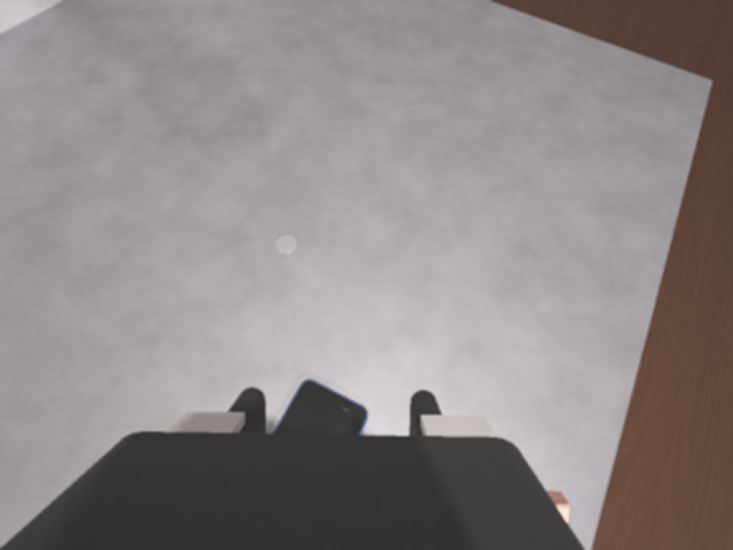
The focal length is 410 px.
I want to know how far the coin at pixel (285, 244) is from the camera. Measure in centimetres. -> approximately 46.6 centimetres
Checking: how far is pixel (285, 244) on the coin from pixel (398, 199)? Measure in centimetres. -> approximately 15.1 centimetres
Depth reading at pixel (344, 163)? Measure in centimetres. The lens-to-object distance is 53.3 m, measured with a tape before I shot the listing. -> It looks closer to 53.3 centimetres, so I'd double-check that 53.3 m.
